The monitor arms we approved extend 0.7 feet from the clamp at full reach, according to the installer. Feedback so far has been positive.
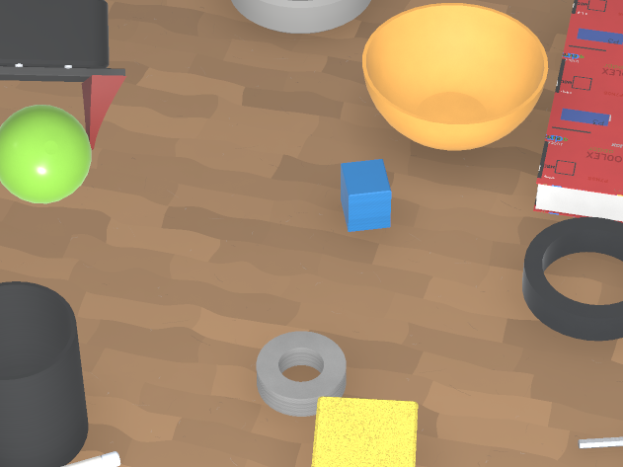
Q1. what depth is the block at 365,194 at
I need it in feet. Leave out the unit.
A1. 5.2

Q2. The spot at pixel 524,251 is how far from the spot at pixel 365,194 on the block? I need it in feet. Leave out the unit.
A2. 0.4

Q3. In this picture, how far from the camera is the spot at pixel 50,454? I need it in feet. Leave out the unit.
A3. 4.8

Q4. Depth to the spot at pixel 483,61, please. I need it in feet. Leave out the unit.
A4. 5.7

